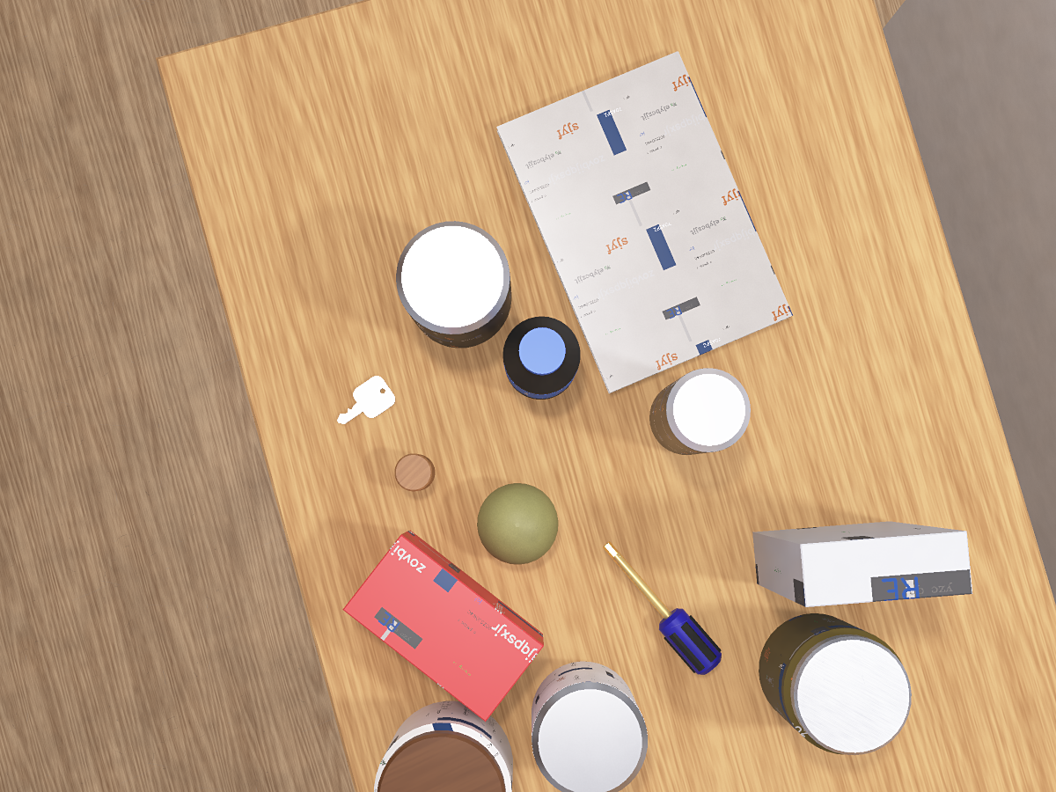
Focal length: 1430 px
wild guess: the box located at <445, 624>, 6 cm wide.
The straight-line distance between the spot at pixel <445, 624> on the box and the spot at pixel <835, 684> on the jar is 25.4 cm.
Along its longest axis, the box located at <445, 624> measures 12 cm.
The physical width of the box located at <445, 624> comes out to 6.8 cm.
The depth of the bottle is 92.5 cm.
